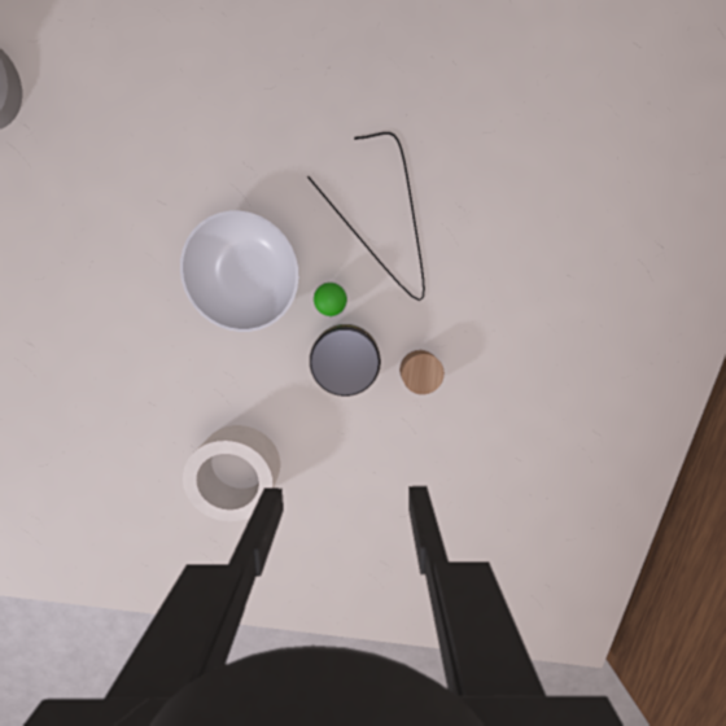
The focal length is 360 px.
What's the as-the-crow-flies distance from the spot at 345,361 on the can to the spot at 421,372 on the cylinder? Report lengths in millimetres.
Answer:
Around 93 mm.
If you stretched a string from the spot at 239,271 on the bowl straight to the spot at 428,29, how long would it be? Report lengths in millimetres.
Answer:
Just about 329 mm.
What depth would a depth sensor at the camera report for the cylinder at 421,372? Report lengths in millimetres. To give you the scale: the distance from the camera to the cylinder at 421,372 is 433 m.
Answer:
Roughly 433 mm. The 433 m figure must have the wrong number or unit.
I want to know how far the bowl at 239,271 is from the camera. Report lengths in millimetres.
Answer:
It's 426 mm away.
